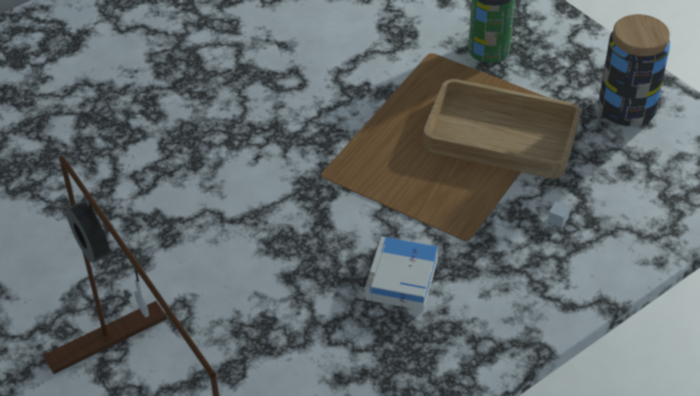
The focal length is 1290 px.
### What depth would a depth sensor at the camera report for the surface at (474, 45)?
2.01 metres.

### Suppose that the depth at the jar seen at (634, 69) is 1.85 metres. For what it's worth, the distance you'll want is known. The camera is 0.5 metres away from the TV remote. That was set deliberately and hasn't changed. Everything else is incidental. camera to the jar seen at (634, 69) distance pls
1.85 metres.

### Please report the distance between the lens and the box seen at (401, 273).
1.71 metres.

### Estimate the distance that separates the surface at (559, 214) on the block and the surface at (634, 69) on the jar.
0.25 metres.

